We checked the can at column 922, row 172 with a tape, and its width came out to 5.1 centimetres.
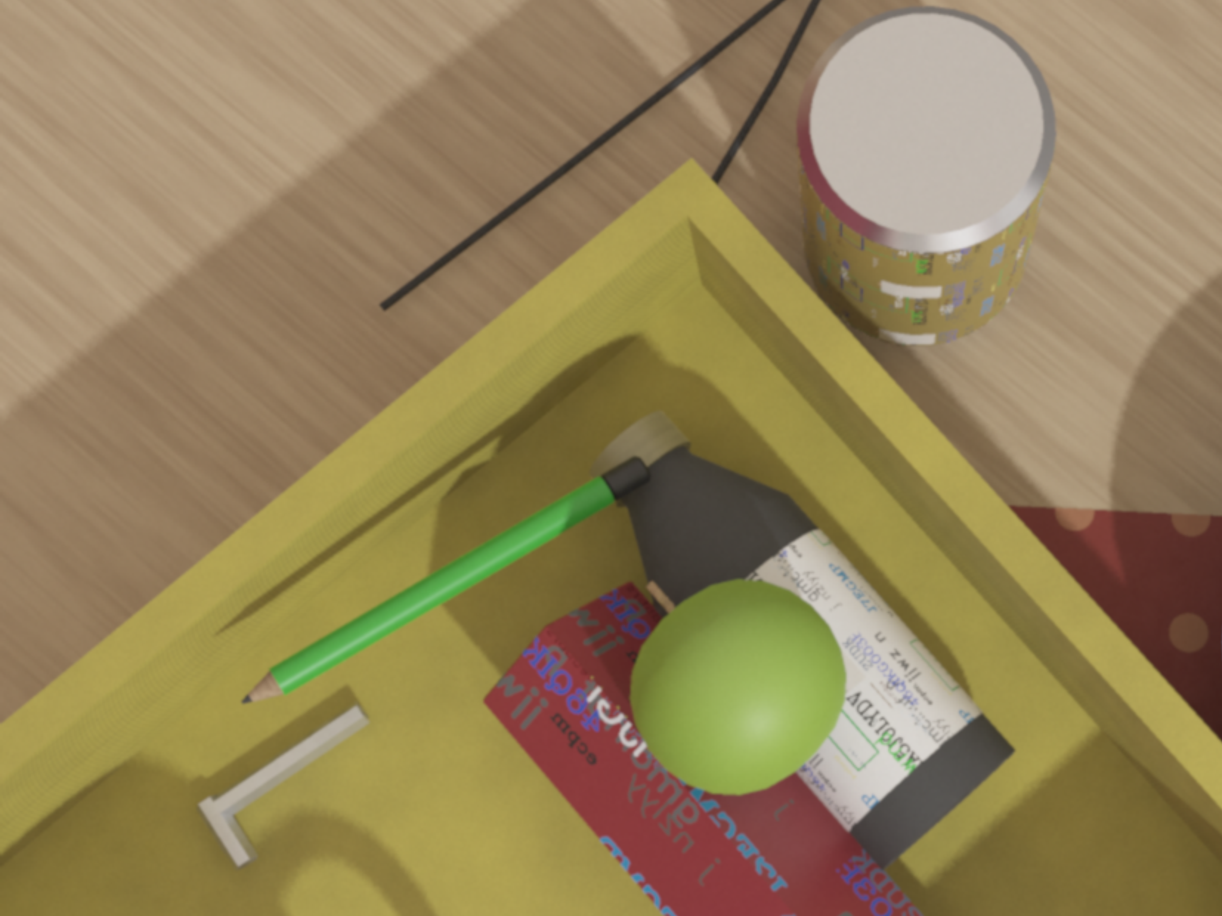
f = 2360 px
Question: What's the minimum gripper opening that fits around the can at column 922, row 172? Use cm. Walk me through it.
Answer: Actual size = 5.1 cm (given)
So the width is 5.1 cm.
